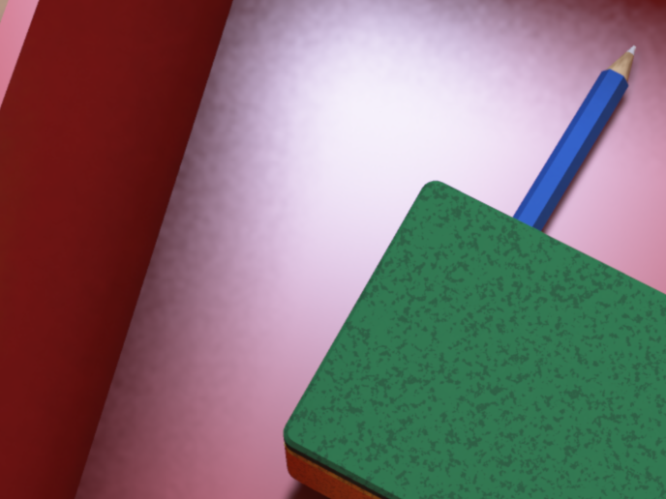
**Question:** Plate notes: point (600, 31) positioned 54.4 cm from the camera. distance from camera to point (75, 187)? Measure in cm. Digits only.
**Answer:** 41.8

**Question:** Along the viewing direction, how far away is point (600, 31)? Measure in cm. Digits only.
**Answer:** 54.4

